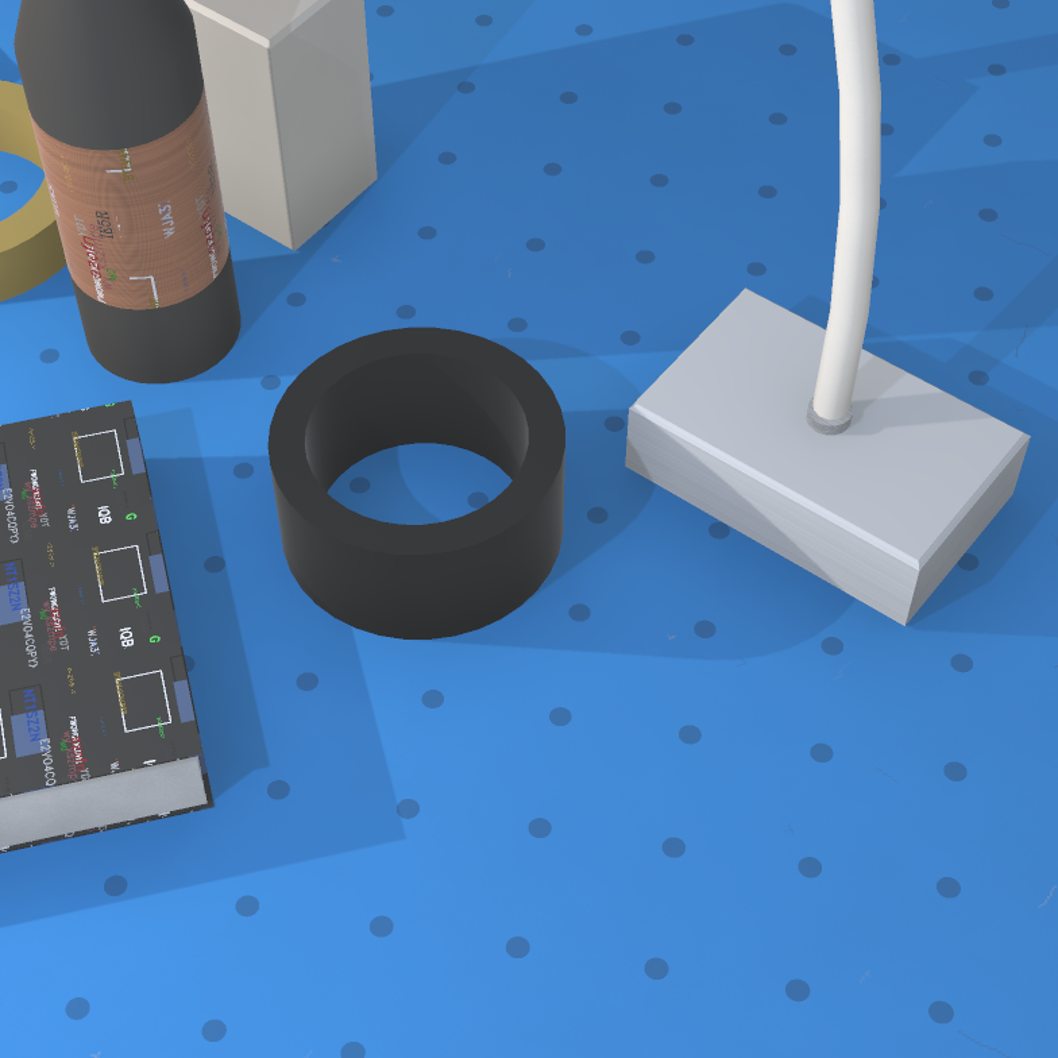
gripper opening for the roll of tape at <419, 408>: 9.7cm
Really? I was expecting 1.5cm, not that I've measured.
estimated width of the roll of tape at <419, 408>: 9.7cm
